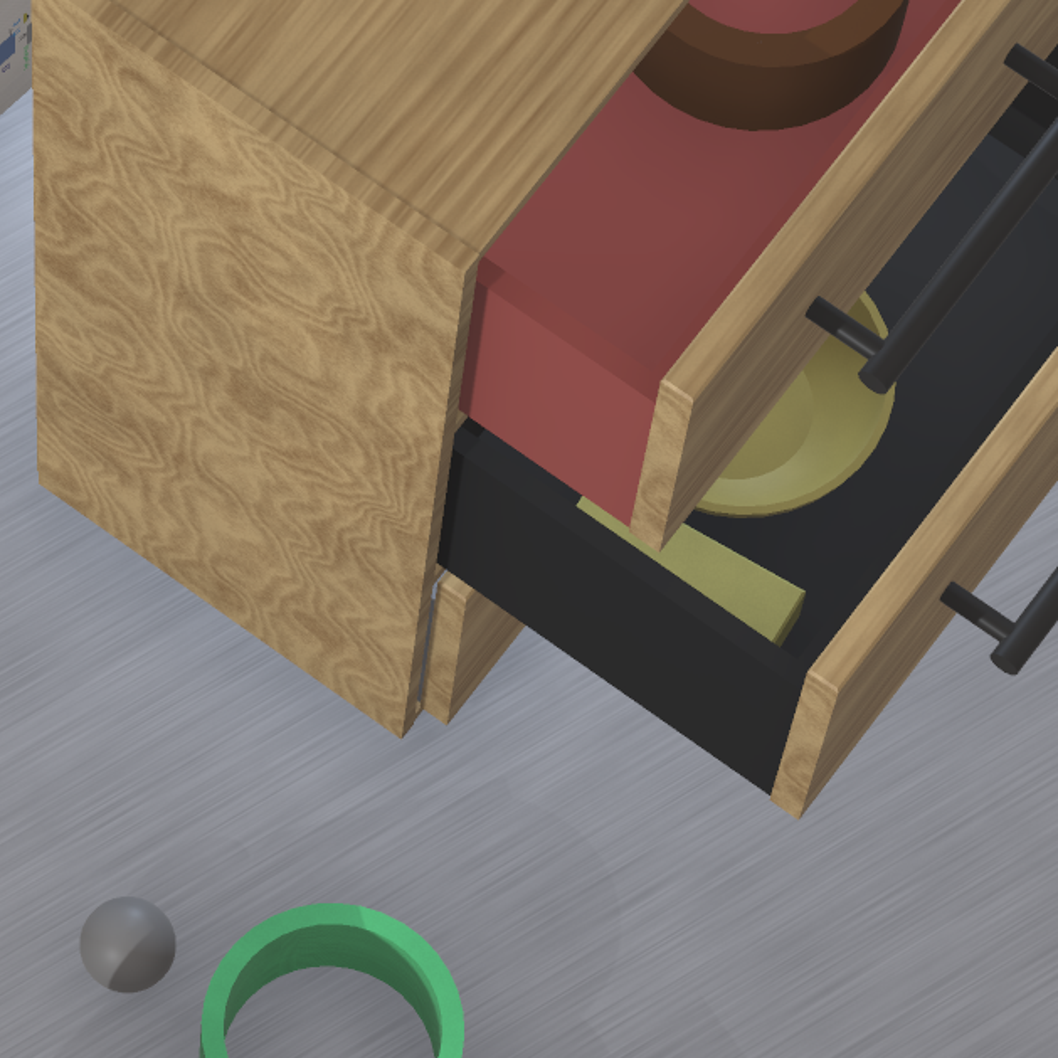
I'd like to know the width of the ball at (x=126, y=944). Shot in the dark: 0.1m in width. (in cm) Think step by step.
Distance from the camera ≈ 234.6 cm
Opposite edges: (79, 944), (175, 944)
Span in the image = 175 − 79 = 96 px
Focal length ≈ 6670 px
Real span = distance from the camera × span in the image ÷ focal length = 234.6 × 96 ÷ 6670 = 3.4 cm
